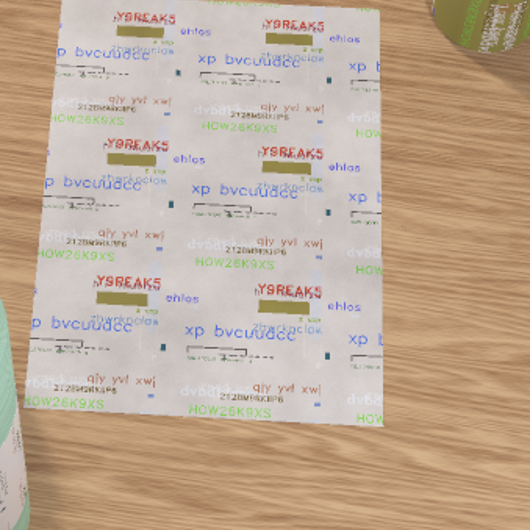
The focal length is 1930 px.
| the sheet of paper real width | 209 mm |
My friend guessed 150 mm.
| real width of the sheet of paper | 209 mm |
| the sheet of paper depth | 1195 mm |
